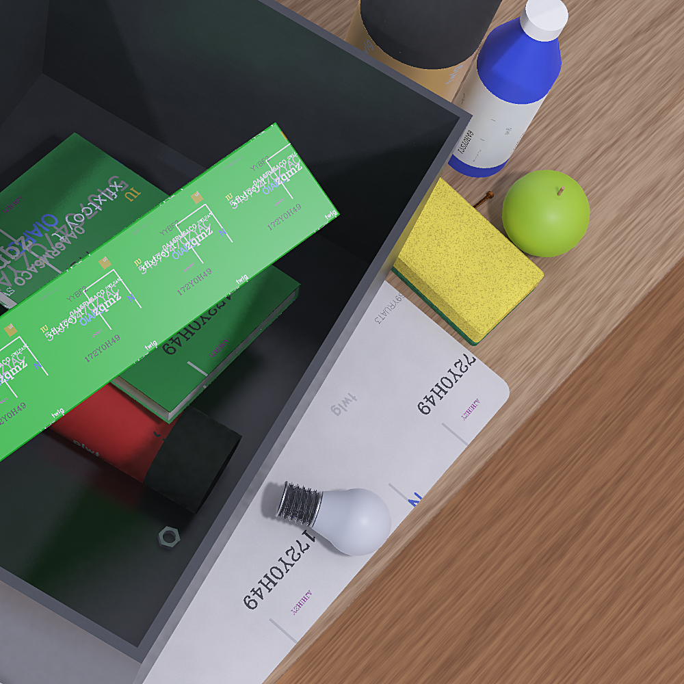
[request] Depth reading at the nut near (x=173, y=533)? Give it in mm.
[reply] Looks like 1145 mm.
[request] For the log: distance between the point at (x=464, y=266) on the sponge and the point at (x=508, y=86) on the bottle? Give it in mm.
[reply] approx 136 mm
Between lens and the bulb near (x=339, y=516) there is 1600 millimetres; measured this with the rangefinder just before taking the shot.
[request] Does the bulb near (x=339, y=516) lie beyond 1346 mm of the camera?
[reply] Yes.
